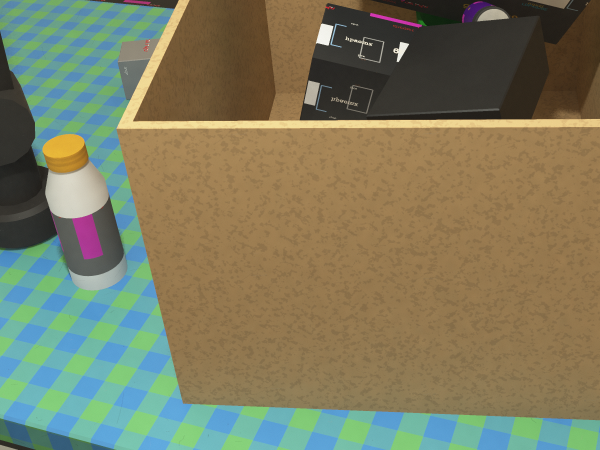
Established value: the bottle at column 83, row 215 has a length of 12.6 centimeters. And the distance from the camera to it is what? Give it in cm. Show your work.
Physical size ~ 12.6 cm (as stated)
Edge pixels: (59, 135), (105, 288)
Size in pixels = sqrt((105 - 59)**2 + (288 - 135)**2) = 160 px
Focal length ~ 960 px
Depth = focal length * physical size / size in pixels = 960 * 12.6 / 160 = 75.6 cm
